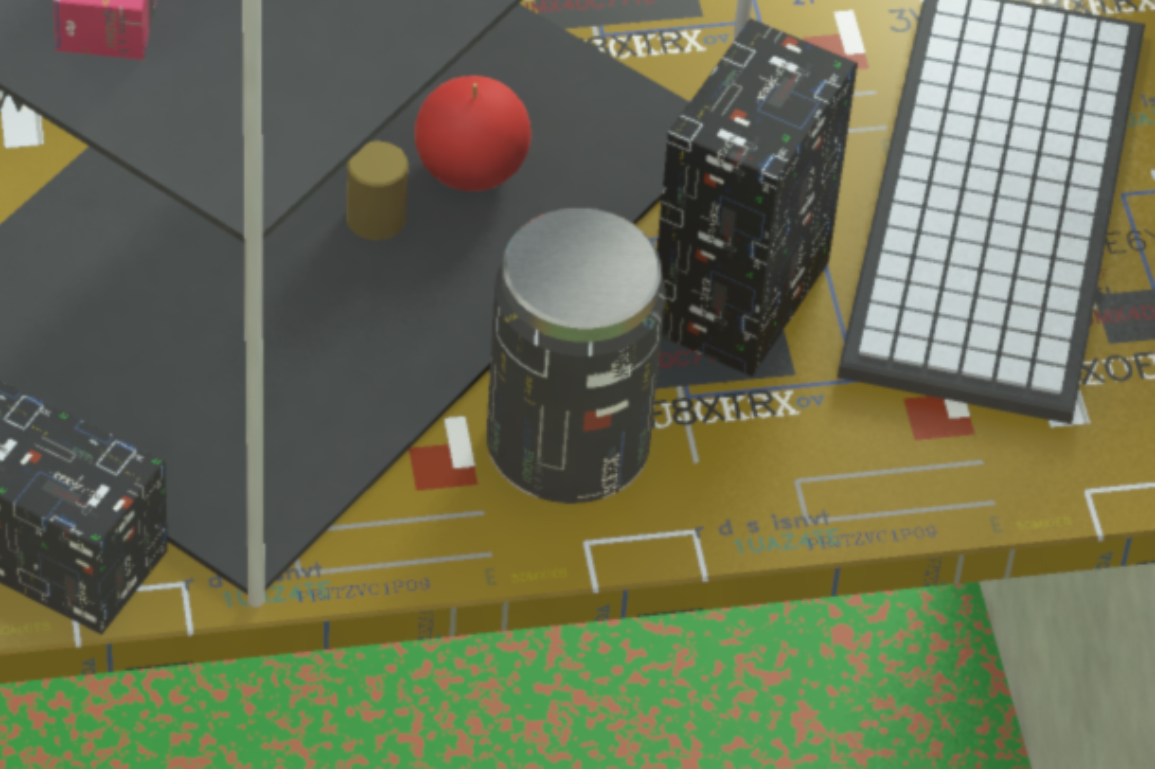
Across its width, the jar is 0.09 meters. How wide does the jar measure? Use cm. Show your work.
Physical size ~ 9.0 cm (as stated)
Answer: 9.0 cm
